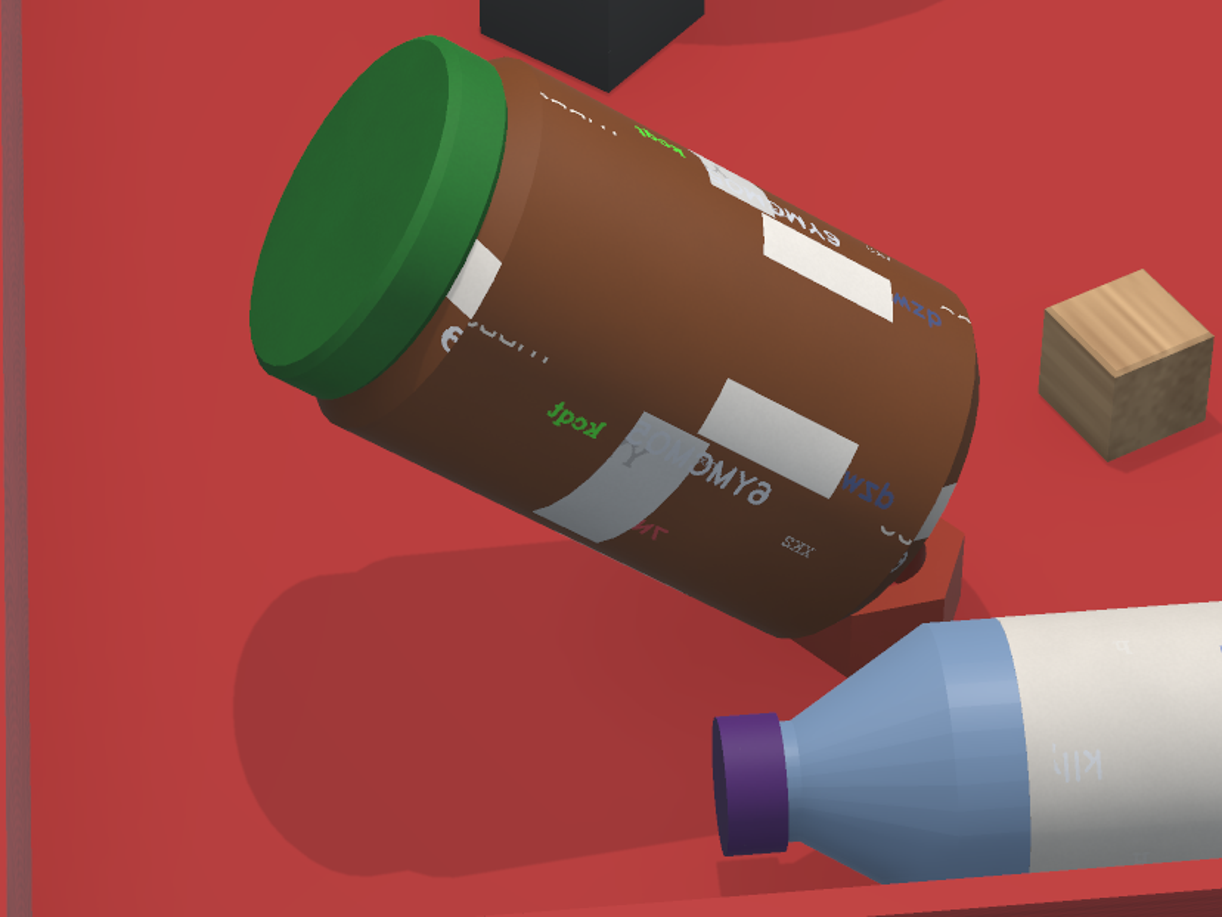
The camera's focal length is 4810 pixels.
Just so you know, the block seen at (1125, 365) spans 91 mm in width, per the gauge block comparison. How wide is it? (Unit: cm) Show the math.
True span = 9.1 cm (your figure)
Answer: 9.1 cm
